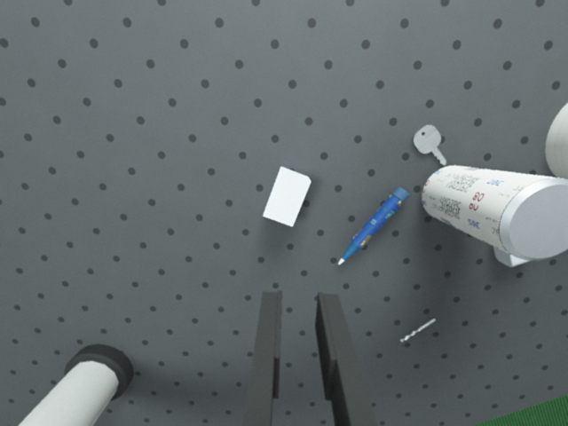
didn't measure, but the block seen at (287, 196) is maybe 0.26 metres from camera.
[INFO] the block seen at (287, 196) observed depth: 0.27 metres
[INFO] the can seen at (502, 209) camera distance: 0.19 metres
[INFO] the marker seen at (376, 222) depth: 0.3 metres
